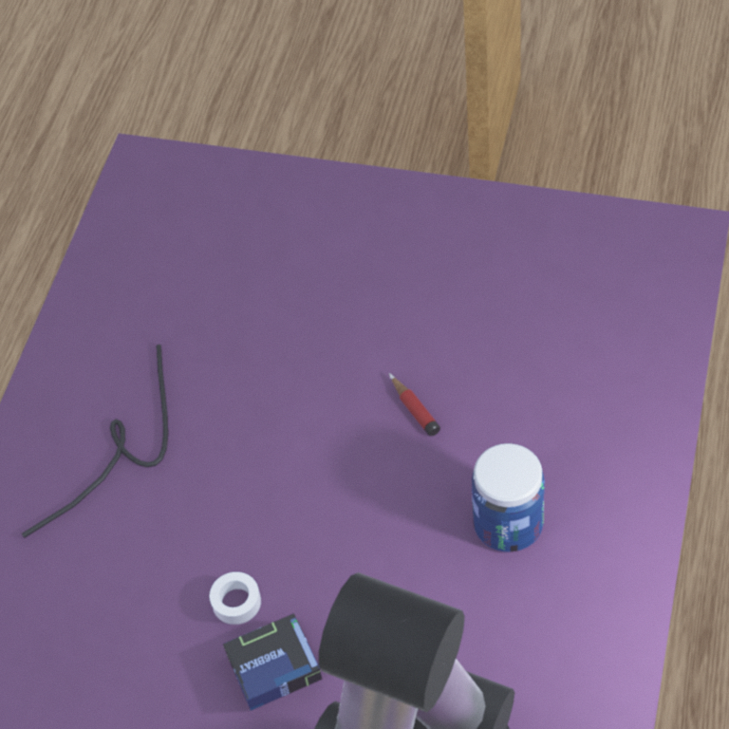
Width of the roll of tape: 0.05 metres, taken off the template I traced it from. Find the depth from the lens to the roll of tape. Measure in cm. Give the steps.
Physical size = 5.0 cm (your figure)
Edges: (213, 605), (258, 590)
Size in the image = sqrt((258 - 213)^2 + (605 - 590)^2) = 47 px
Focal length: about 1620 px
Distance from the camera = focal length * physical size / size in the image = 1620 * 5.0 / 47 = 172.3 cm
